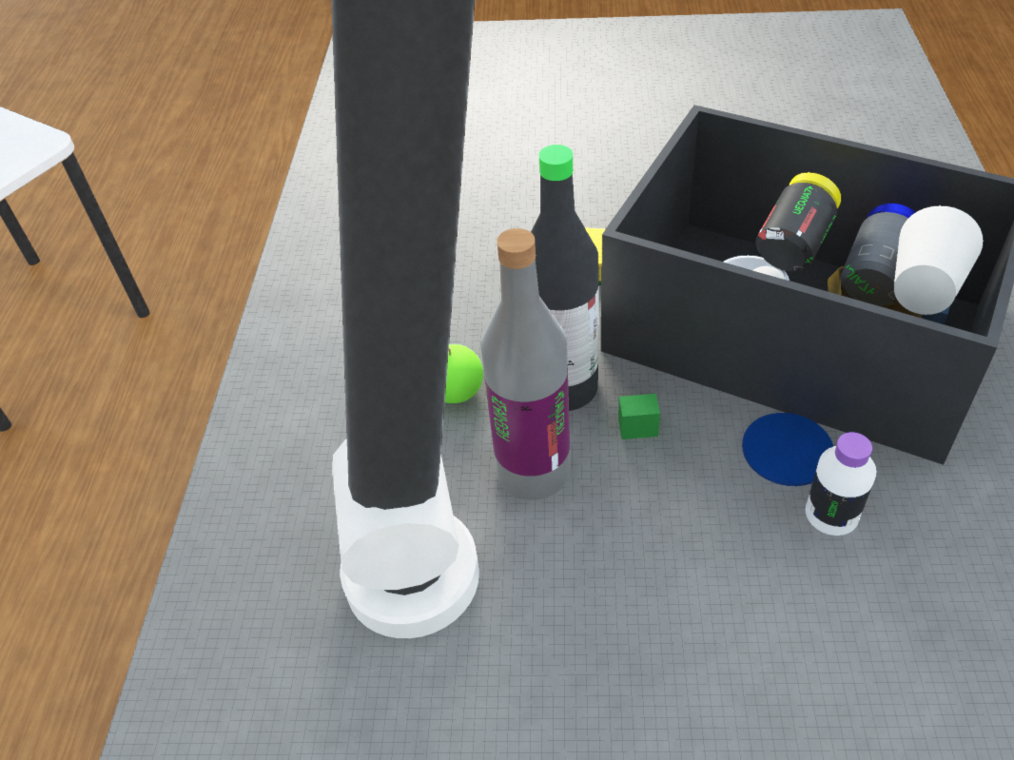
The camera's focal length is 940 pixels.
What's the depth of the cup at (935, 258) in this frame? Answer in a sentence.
In camera coordinates, the cup at (935, 258) has a depth of 88 centimeters.
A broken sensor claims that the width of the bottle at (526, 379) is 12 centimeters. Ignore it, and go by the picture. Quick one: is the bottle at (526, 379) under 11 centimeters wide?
yes
